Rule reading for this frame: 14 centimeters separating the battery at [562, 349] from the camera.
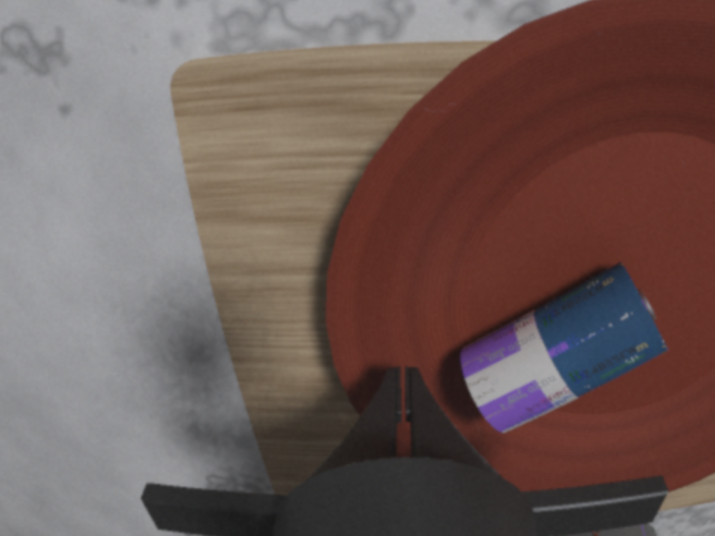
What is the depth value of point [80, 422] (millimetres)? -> about 231 millimetres
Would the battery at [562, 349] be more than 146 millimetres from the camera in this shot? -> no
